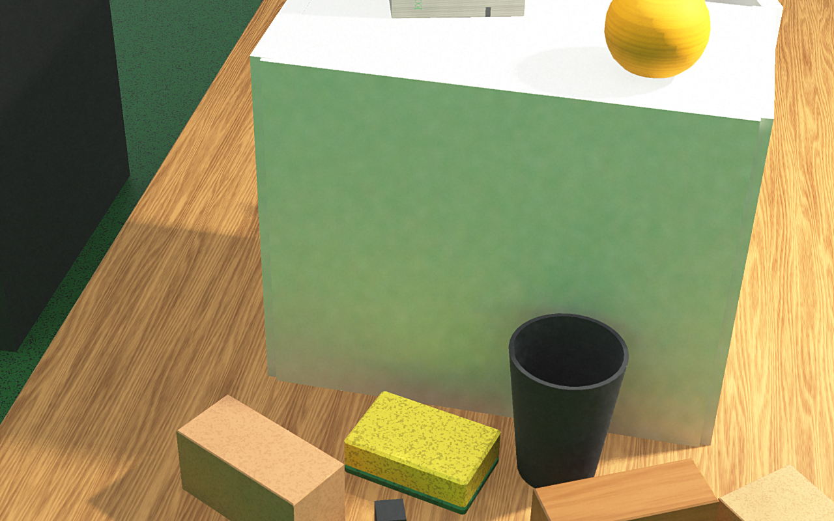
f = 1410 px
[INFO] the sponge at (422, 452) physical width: 6.3 centimetres
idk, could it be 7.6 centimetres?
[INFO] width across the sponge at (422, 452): 6.3 centimetres
